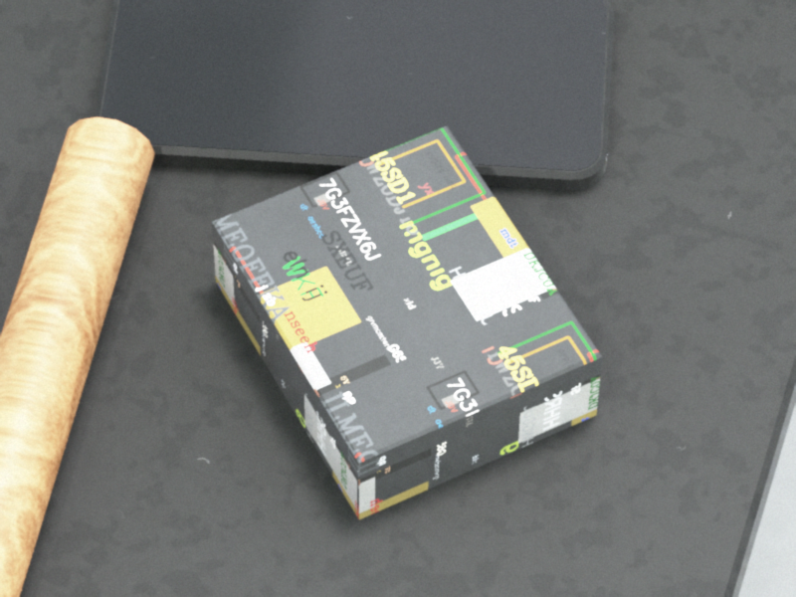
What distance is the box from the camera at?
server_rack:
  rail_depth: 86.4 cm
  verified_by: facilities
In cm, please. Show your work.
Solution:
True size ~ 7.4 cm
Endpoints: (282, 391), (526, 245)
Size in pixels = sqrt((526 - 282)**2 + (391 - 245)**2) = 284 px
Focal length ~ 3340 px
Distance = focal length * true size / size in pixels = 3340 * 7.4 / 284 = 87.0 cm
